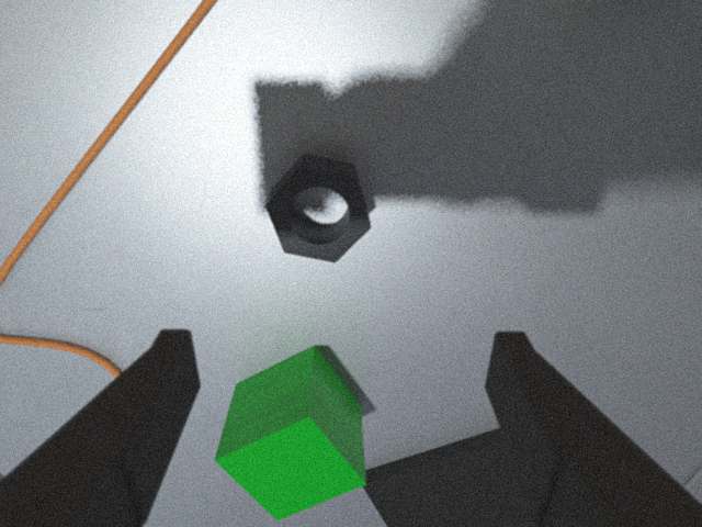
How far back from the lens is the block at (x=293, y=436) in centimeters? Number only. 20
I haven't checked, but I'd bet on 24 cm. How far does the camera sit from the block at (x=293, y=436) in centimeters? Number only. 20
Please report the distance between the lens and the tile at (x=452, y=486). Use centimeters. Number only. 28
